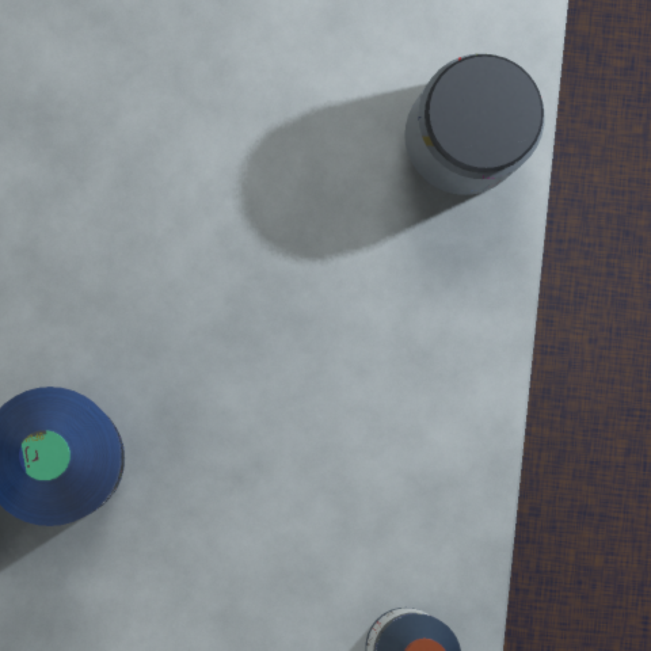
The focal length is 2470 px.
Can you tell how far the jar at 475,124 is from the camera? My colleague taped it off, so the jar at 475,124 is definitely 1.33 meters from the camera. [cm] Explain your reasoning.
Distance = 133.0 cm (from the question)
There's nothing to calculate: the depth is 133.0 cm.
